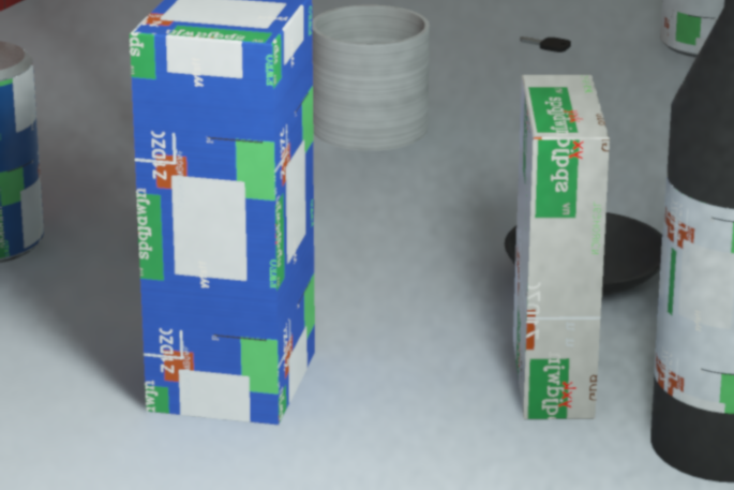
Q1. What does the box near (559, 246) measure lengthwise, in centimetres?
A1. 18

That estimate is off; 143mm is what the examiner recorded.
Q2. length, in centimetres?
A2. 14.3

